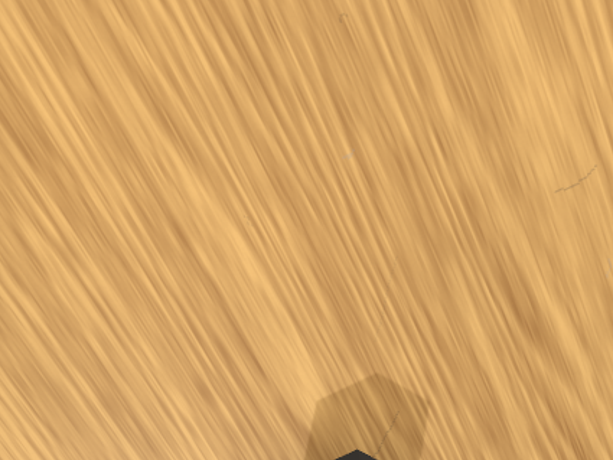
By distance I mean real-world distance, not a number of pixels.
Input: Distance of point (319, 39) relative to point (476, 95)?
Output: around 42 mm
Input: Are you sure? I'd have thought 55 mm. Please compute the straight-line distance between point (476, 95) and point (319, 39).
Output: around 42 mm
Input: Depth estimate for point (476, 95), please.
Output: around 185 mm
